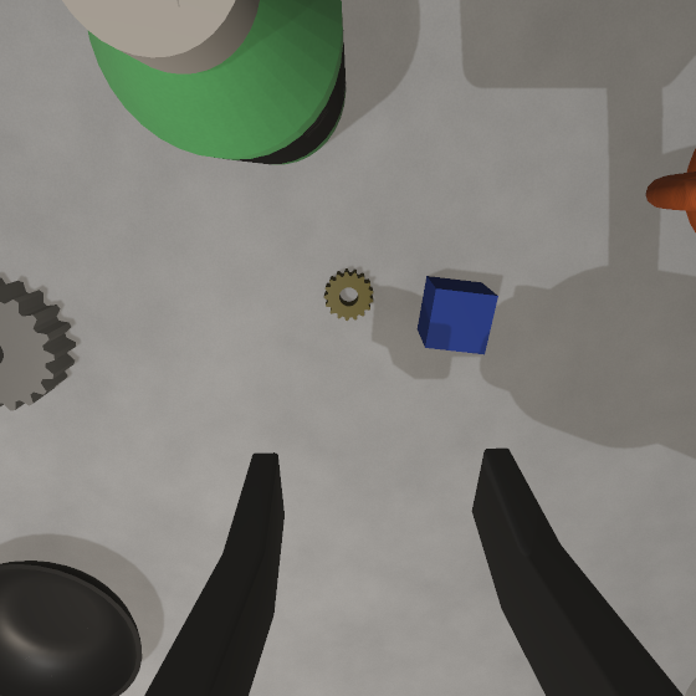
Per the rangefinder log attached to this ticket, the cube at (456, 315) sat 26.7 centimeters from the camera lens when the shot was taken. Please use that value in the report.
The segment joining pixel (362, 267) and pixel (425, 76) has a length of 10.9 centimeters.
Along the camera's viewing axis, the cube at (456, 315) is 26.7 centimeters out.
